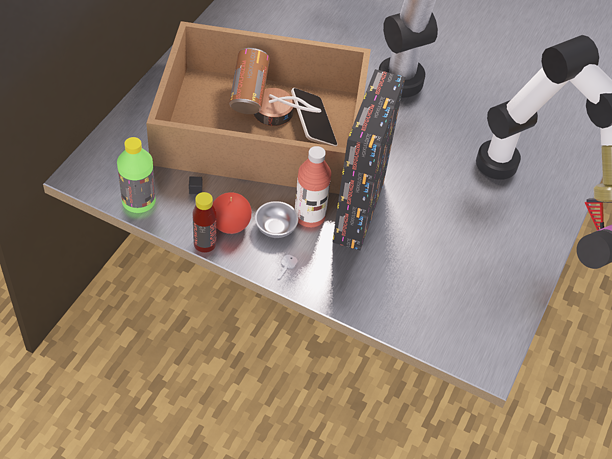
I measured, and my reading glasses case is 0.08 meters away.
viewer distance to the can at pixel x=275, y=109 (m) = 2.01
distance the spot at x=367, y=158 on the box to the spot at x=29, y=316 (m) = 1.16
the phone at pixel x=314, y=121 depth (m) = 2
